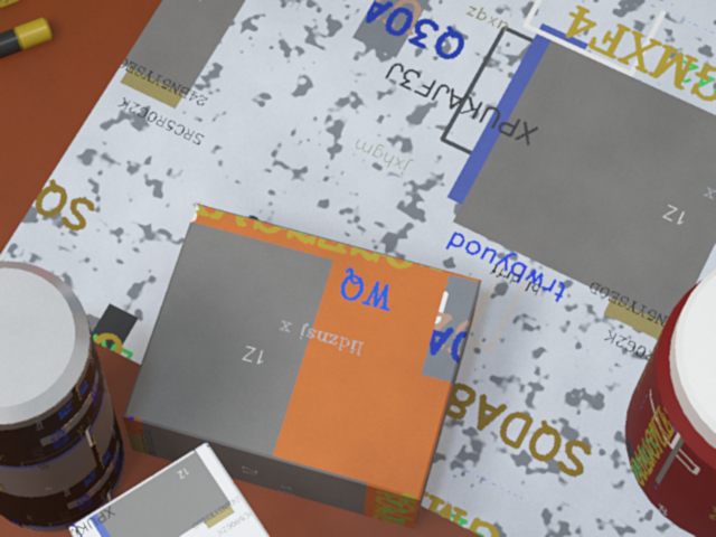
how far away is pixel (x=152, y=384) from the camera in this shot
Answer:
approximately 69.5 centimeters
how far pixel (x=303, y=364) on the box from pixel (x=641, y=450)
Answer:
approximately 12.3 centimeters
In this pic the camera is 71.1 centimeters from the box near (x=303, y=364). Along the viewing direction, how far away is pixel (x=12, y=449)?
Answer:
approximately 62.9 centimeters
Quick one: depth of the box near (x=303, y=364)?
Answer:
71.1 centimeters
